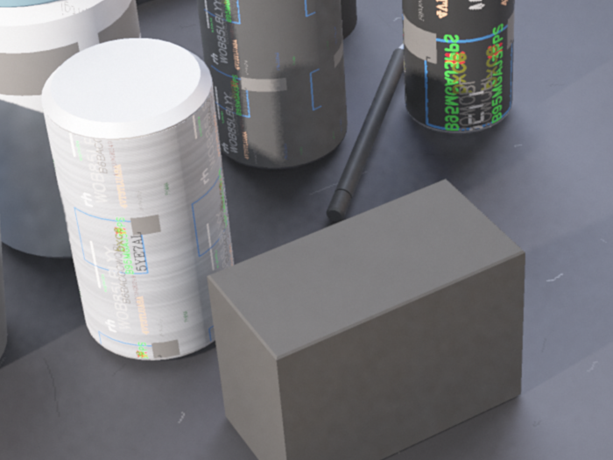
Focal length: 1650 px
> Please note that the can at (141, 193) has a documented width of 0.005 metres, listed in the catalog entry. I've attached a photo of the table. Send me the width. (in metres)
That 0.005 metres doesn't fit this picture. I'd estimate 0.064 metres.
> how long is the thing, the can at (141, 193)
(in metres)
Somewhere around 0.133 metres.
